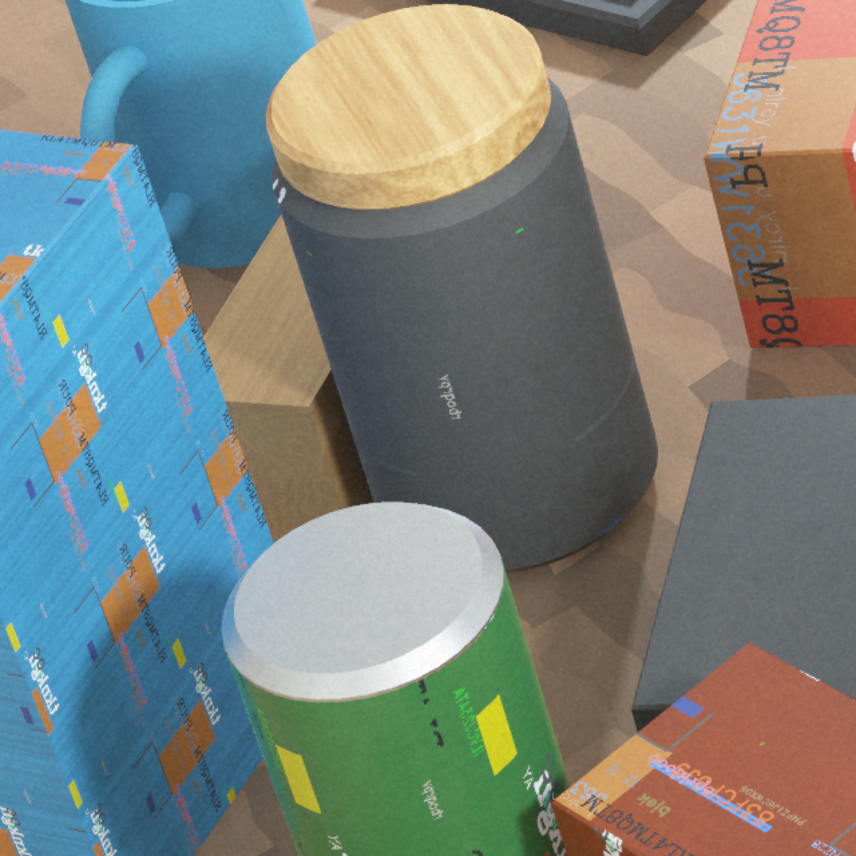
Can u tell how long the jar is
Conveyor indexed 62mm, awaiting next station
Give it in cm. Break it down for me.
Depth ≈ 115.4 cm
Edge pixels: (379, 14), (550, 562)
Apparent size = √((550 − 379)² + (562 − 14)²) = 574 px
Focal length ≈ 4380 px
True size = depth × apparent size / focal length = 115.4 × 574 / 4380 = 15.1 cm
